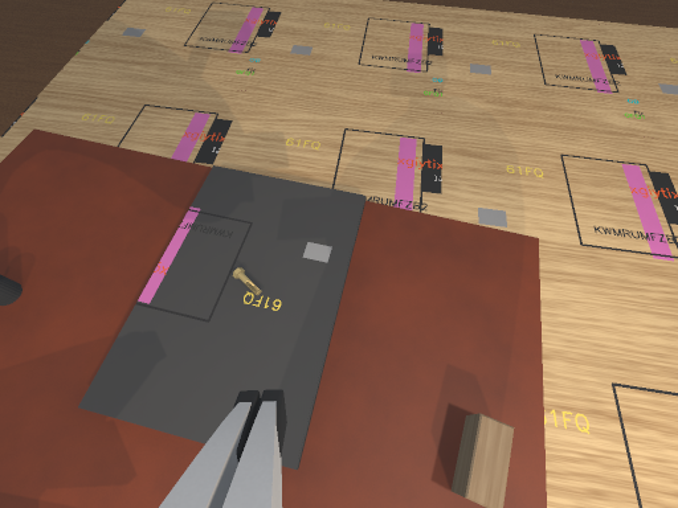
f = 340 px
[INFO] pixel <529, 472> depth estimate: 8.4 inches
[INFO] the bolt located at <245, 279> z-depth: 10 inches
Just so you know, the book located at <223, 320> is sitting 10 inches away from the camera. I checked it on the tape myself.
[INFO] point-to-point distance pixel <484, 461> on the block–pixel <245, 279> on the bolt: 7.9 inches
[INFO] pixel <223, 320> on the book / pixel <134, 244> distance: 4.8 inches
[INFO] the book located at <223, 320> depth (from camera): 10 inches
